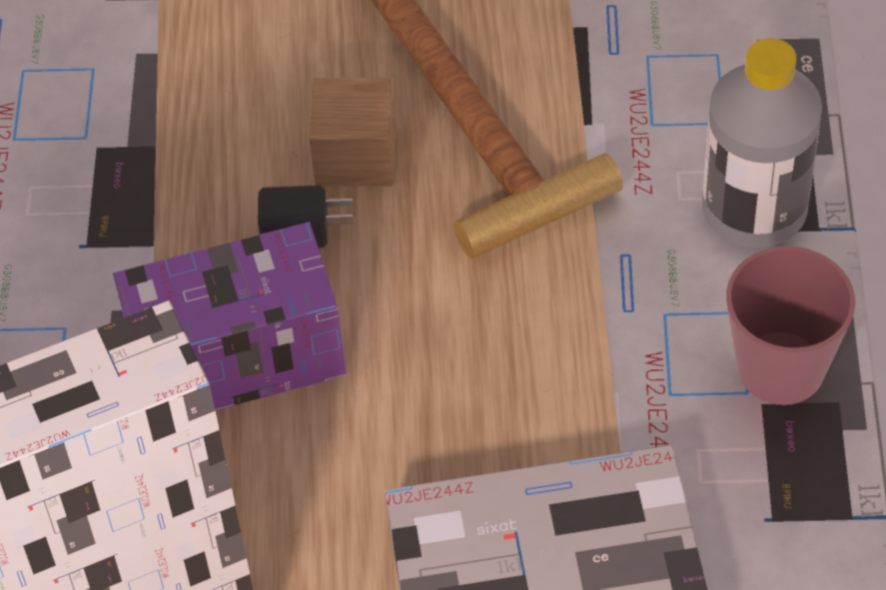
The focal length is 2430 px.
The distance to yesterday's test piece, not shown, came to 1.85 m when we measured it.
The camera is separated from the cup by 1.5 m.
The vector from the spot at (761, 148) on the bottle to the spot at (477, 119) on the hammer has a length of 0.21 m.
